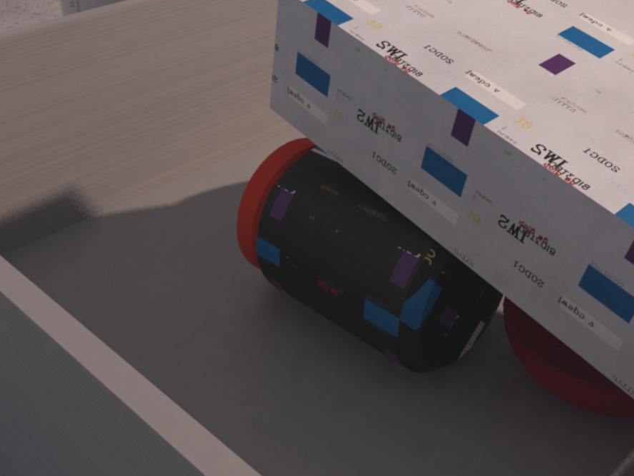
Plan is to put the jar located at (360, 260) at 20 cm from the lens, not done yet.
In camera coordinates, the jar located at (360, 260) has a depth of 33.6 cm.
